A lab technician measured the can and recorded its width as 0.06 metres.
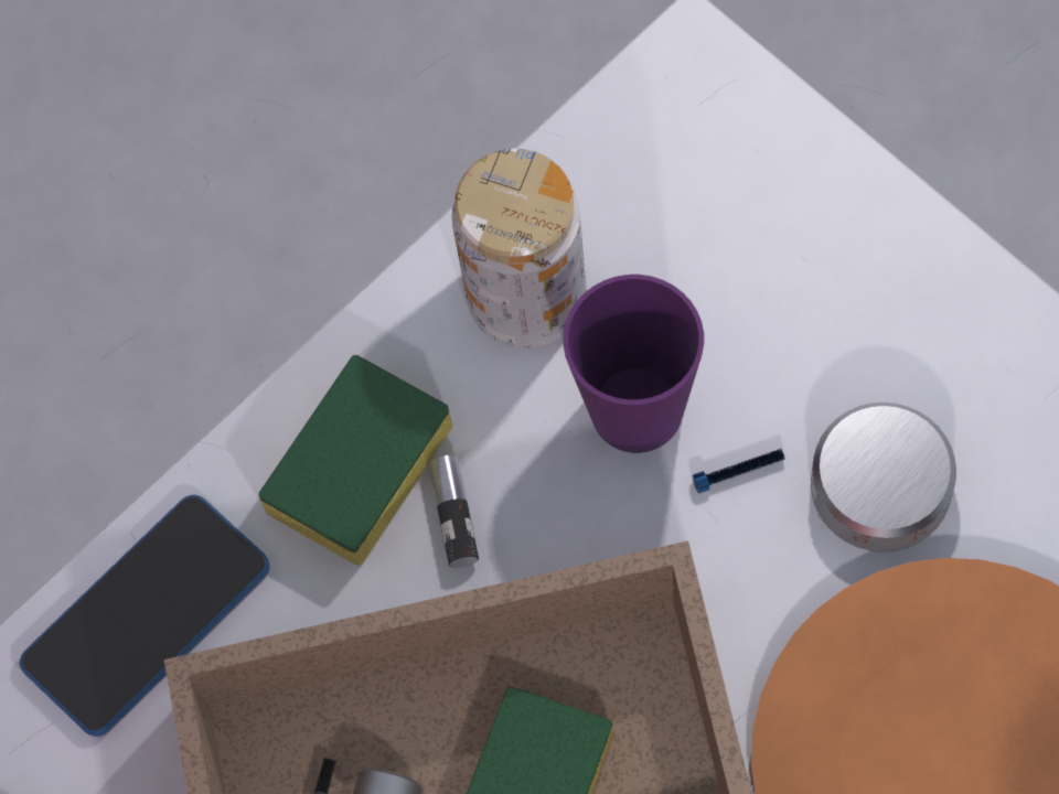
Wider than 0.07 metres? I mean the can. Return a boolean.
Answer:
false
